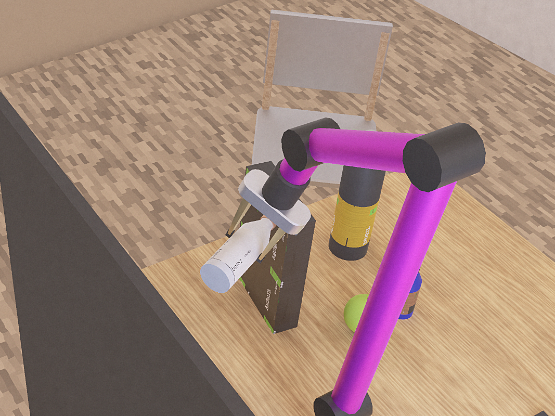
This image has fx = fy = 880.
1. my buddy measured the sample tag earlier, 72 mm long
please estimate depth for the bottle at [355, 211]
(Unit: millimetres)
Close to 1839 mm.
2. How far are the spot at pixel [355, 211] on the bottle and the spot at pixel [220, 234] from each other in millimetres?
roughly 1576 mm
